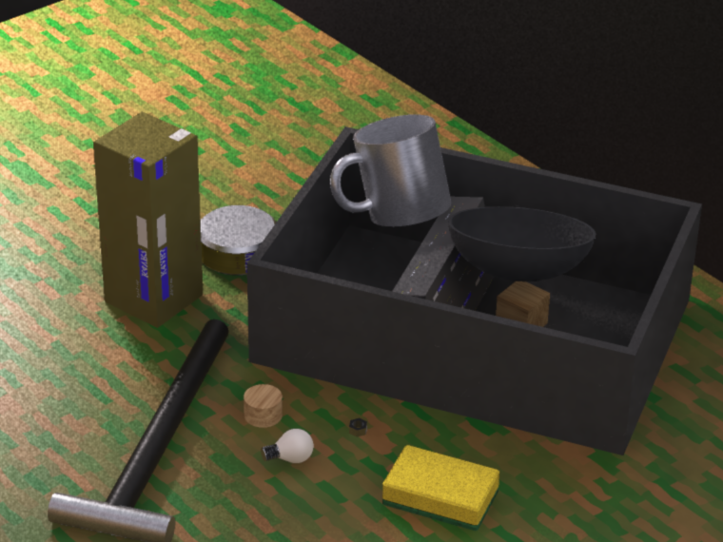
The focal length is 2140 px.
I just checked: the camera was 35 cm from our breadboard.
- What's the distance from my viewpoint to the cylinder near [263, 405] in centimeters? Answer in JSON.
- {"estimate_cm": 201}
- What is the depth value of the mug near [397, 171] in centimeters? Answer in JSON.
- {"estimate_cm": 211}
